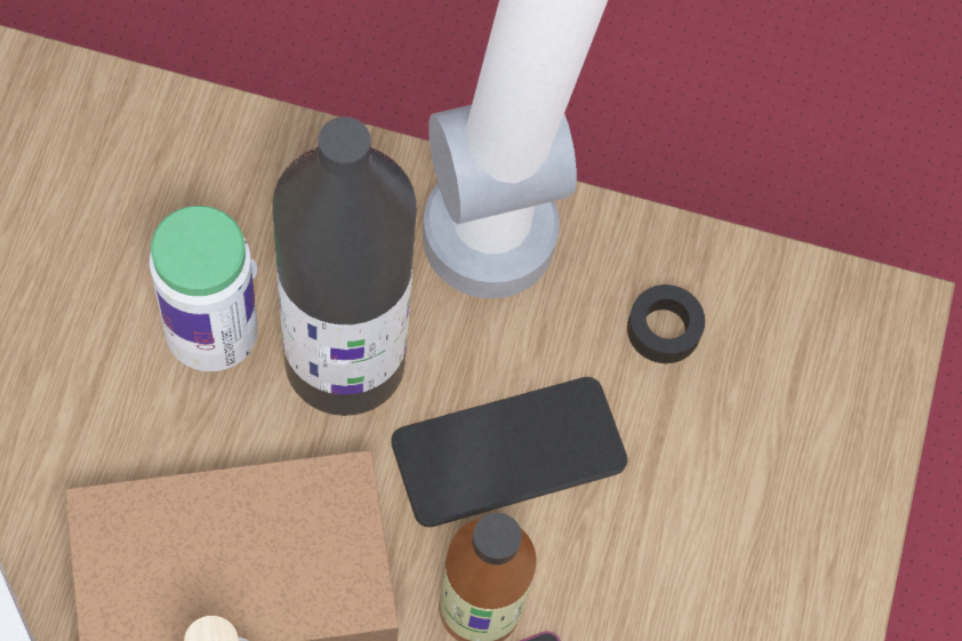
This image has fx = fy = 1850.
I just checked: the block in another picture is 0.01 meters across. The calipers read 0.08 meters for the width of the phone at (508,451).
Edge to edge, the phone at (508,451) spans 0.08 meters.
